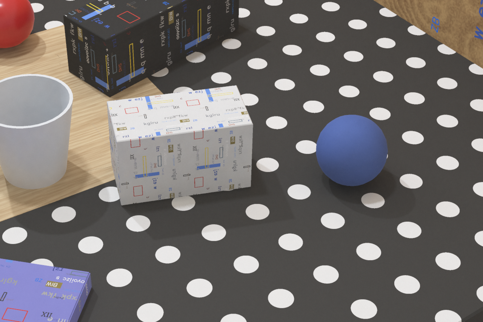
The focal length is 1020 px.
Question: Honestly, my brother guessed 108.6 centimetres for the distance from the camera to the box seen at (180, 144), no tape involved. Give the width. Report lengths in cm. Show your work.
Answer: Distance ≈ 92.8 cm
Endpoints: (110, 153), (252, 136)
Apparent size = √((252 − 110)² + (153 − 136)²) = 143 px
Actual size = distance × apparent size / focal length = 92.8 × 143 / 1020 = 13.0 cm
